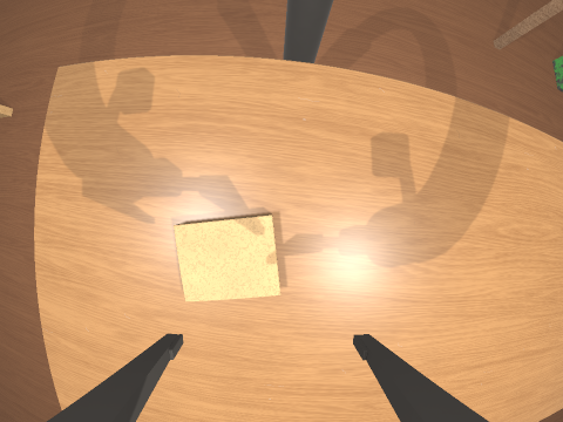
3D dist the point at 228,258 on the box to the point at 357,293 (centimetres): 16.5
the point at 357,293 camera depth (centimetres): 33.9
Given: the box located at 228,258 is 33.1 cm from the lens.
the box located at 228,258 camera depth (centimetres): 33.1
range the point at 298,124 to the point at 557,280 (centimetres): 61.4
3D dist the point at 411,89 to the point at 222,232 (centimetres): 32.9
